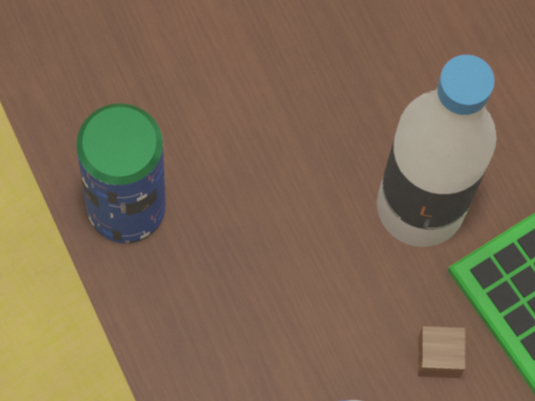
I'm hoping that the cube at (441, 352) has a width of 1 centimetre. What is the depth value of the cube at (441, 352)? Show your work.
Physical span: about 3.0 cm
Edges: (418, 352), (464, 352)
Span in the image = 464 - 418 = 46 px
Focal length: about 1950 px
Distance = focal length * physical span / span in the image = 1950 * 3.0 / 46 = 127.2 cm
